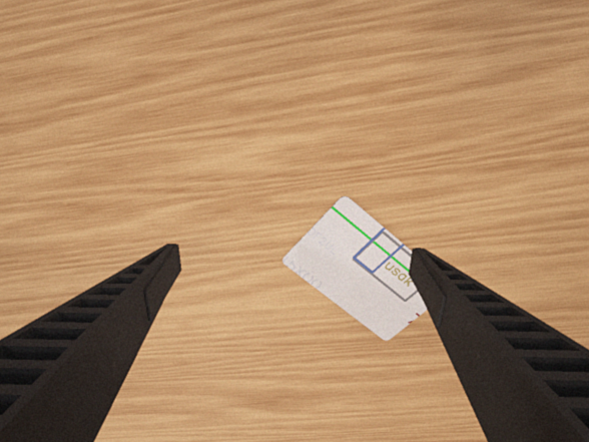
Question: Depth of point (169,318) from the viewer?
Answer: 23.1 centimeters

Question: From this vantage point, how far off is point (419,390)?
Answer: 24 centimeters

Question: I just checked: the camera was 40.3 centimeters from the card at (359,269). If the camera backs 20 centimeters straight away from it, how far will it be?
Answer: 60.3 centimeters

